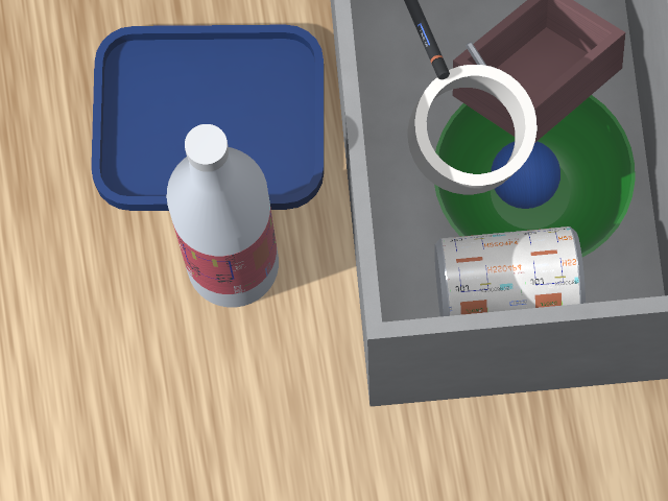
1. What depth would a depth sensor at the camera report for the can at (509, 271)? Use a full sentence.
Seen from the camera, the can at (509, 271) lies at a depth of 6 feet.
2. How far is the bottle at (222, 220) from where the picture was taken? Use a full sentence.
In camera coordinates, the bottle at (222, 220) has a depth of 5.8 feet.
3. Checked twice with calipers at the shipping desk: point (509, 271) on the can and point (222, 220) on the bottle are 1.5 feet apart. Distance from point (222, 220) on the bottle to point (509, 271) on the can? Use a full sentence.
From point (509, 271) on the can to point (222, 220) on the bottle it is 1.5 feet.
